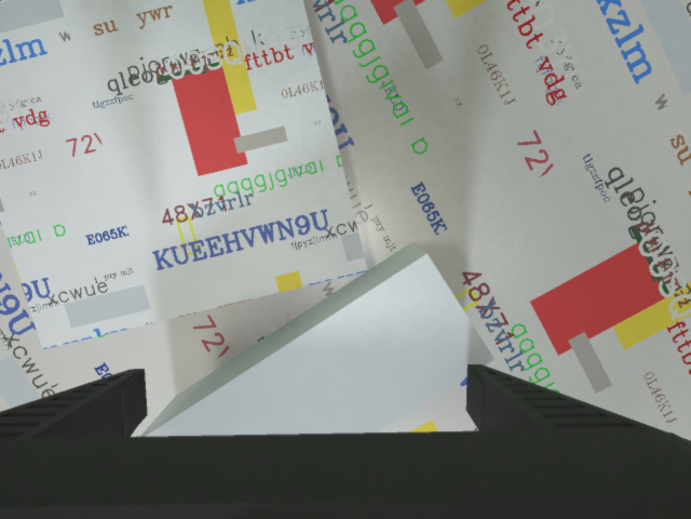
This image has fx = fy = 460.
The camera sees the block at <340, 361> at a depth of 160 mm.
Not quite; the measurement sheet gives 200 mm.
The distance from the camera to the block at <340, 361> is 200 mm.
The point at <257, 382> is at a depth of 201 mm.
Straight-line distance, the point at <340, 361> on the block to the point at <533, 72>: 174 mm.
